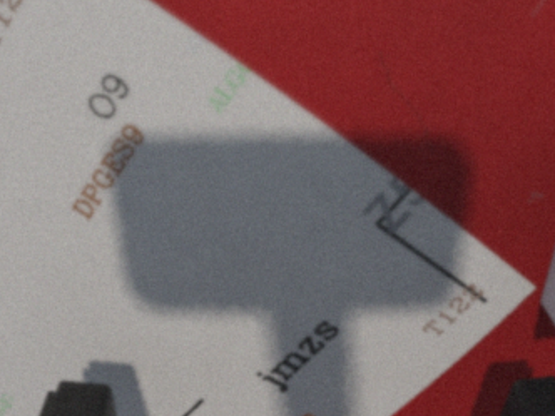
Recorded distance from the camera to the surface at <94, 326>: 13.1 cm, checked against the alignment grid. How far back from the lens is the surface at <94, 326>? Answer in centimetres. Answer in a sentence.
The range from the camera to the surface at <94, 326> is 13.1 cm.

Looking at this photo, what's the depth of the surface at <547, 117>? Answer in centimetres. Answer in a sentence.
Relative to the camera, the surface at <547, 117> sits at a depth of 10.9 cm.

